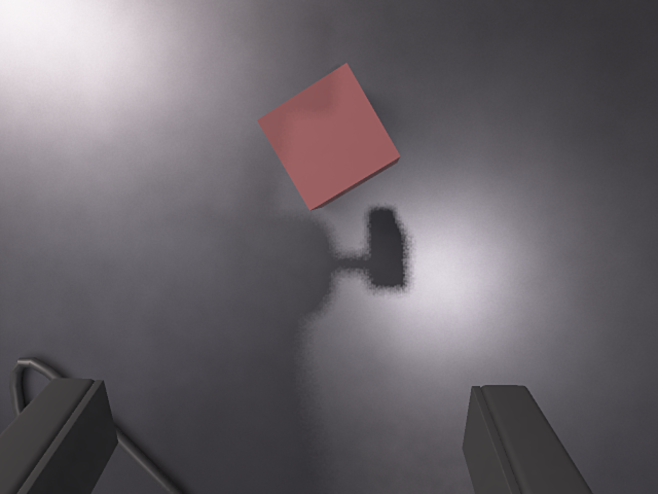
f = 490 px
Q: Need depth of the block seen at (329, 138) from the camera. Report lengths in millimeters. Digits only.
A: 199
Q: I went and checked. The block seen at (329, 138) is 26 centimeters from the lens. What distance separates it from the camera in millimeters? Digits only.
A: 260
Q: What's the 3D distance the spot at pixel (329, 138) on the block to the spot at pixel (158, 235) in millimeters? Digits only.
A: 149
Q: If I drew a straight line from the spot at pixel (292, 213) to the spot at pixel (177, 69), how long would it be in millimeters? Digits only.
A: 122
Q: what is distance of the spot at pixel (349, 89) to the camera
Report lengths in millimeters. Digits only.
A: 256
